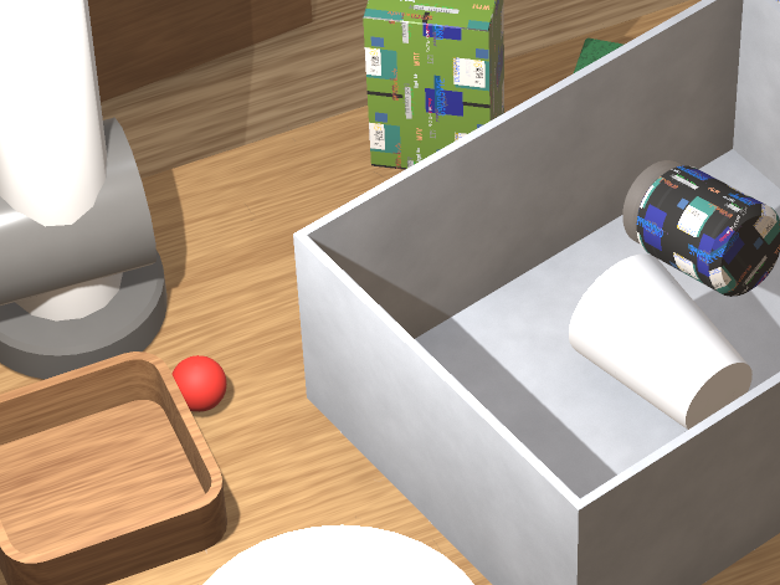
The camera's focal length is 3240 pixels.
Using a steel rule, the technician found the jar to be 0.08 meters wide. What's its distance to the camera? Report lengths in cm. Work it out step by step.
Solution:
Real size: about 8.0 cm (given)
Endpoints: (678, 270), (725, 184)
Size in the image = sqrt((725 - 678)^2 + (270 - 184)^2) = 98 px
Distance = focal length * real size / size in the image = 3240 * 8.0 / 98 = 264.5 cm
